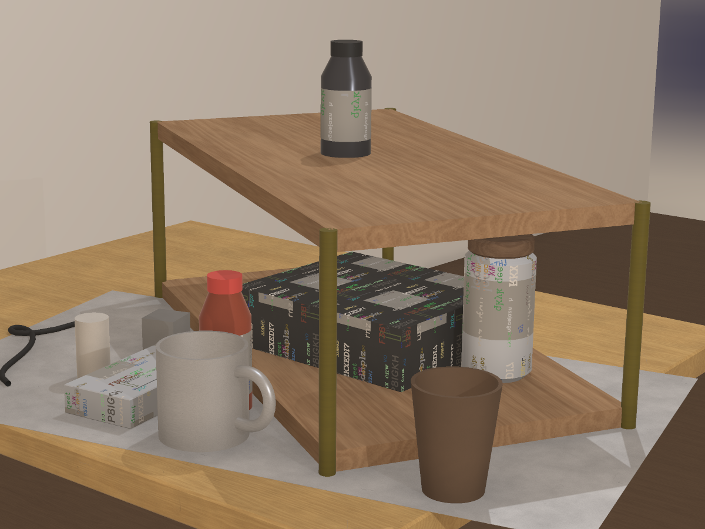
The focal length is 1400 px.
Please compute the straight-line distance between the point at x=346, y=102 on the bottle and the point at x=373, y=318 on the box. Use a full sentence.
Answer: The Euclidean distance from the point at x=346, y=102 on the bottle to the point at x=373, y=318 on the box measures 0.21 m.
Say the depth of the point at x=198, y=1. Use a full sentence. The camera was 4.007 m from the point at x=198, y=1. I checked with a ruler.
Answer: The distance between the lens and the point at x=198, y=1 is 4.007 m.
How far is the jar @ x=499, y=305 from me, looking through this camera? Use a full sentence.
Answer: The distance between the lens and the jar @ x=499, y=305 is 1.203 m.
